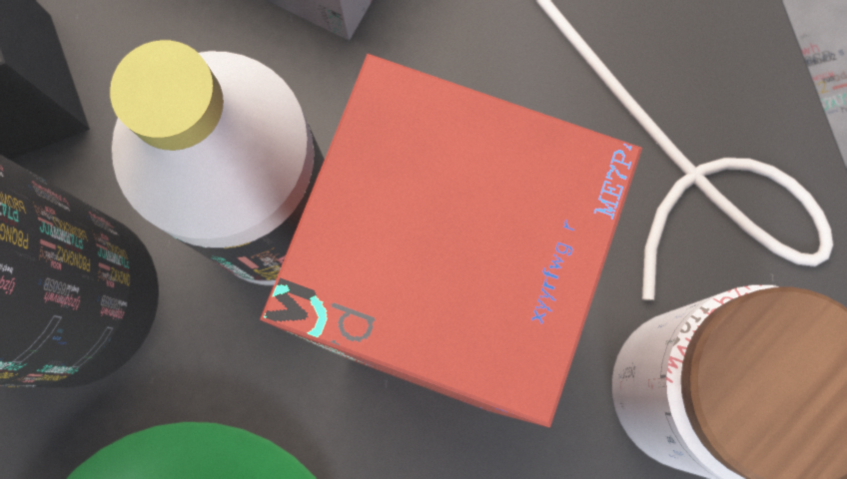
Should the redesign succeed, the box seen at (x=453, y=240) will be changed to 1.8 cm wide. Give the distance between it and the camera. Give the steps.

Physical size: about 7.2 cm
Edge pixels: (312, 192), (595, 289)
Size in pixels = sqrt((595 - 312)^2 + (289 - 192)^2) = 299 px
Focal length: about 820 px
Distance = focal length * physical size / size in pixels = 820 * 7.2 / 299 = 19.7 cm
